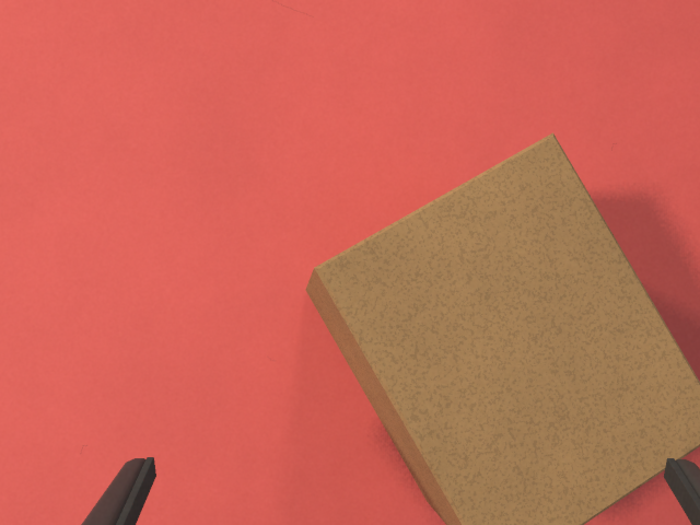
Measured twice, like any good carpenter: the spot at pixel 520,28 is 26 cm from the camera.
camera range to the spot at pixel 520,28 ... 26 cm
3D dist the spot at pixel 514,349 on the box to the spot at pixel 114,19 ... 17.8 cm
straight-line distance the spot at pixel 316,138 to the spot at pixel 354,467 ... 11.3 cm
